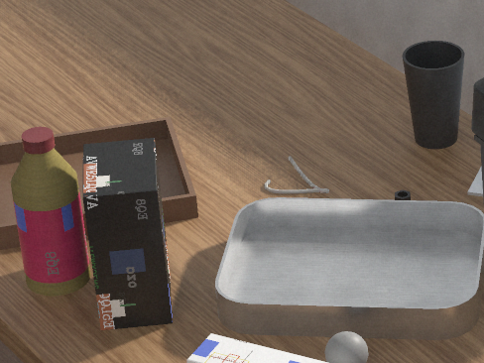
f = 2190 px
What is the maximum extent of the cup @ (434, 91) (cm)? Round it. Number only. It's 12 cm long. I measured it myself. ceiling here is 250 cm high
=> 12
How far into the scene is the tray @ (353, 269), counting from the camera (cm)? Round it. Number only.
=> 225
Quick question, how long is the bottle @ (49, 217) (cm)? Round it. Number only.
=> 18
